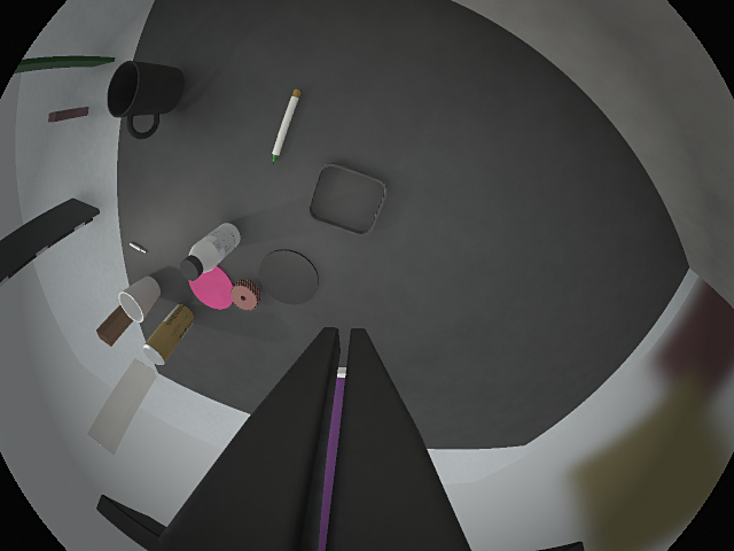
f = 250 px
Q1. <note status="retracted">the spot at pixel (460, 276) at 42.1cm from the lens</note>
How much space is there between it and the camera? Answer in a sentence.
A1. The depth of the spot at pixel (460, 276) is 38.1cm.

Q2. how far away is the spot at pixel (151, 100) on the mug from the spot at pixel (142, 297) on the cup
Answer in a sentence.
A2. As the crow flies, the spot at pixel (142, 297) on the cup to the spot at pixel (151, 100) on the mug is 35.6cm.

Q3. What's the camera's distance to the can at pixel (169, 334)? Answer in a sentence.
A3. The can at pixel (169, 334) sits 36.3cm from the camera.

